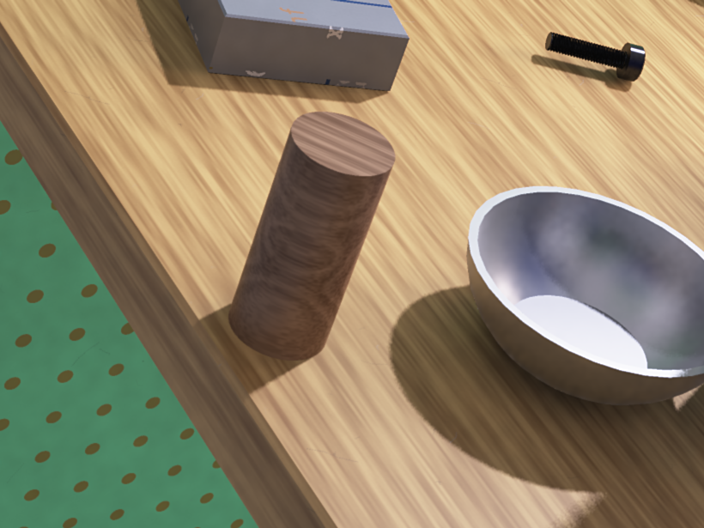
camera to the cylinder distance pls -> 547 mm
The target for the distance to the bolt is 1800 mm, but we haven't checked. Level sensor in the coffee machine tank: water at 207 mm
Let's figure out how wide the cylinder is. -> 30 mm
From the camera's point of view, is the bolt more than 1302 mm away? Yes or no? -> No
